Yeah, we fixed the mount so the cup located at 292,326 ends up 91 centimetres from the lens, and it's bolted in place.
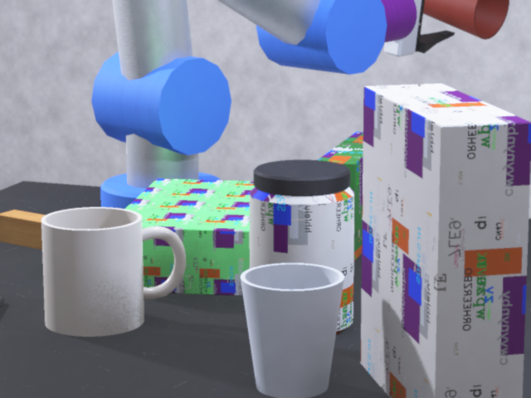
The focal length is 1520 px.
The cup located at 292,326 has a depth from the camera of 91 centimetres.
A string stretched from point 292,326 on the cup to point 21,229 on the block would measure 44.6 centimetres.
